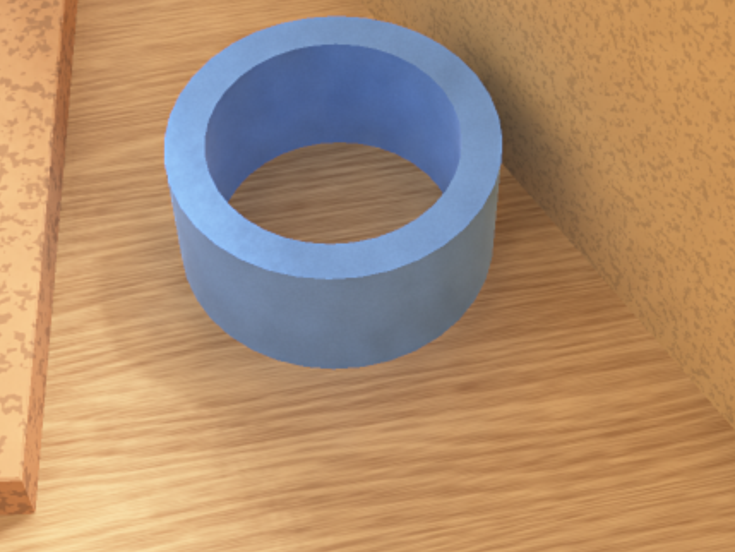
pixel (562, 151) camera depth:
0.474 metres
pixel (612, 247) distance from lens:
0.475 metres
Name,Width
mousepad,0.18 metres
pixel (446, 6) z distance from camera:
0.498 metres
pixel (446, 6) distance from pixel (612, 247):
0.095 metres
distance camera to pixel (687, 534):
0.442 metres
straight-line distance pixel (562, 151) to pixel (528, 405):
0.077 metres
